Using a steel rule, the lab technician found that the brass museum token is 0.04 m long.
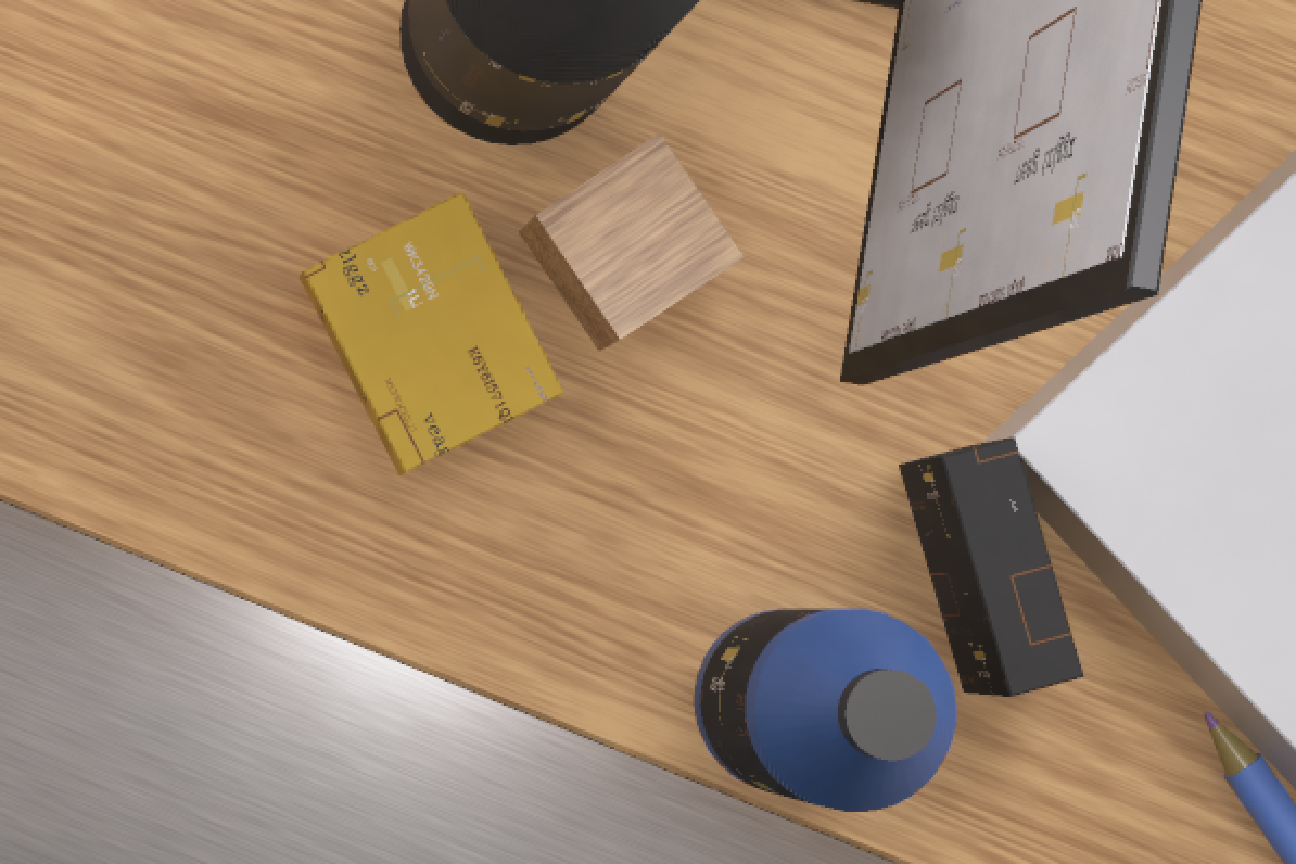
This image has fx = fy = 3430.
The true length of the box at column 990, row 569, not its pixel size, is 0.09 m.
